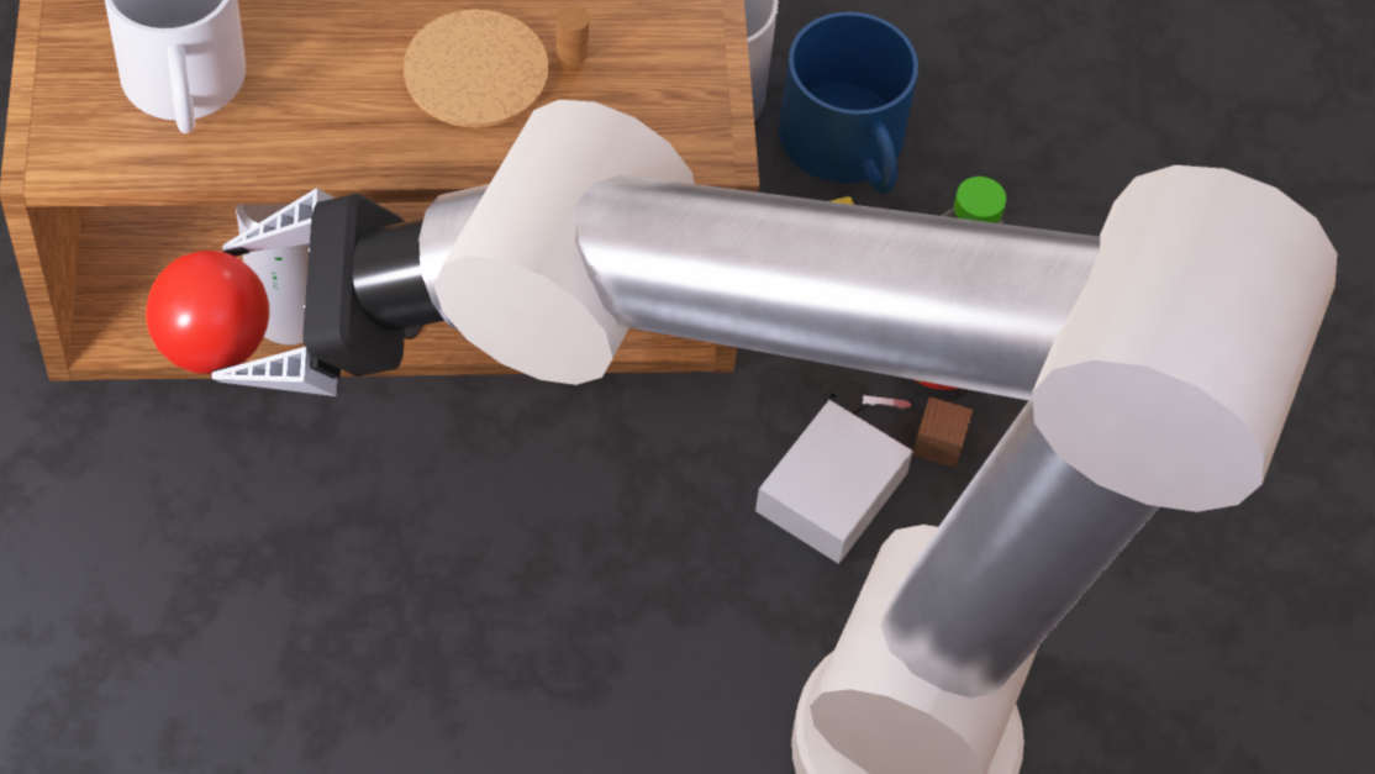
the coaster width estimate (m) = 0.09
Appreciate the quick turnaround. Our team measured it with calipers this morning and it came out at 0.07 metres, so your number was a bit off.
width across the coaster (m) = 0.07
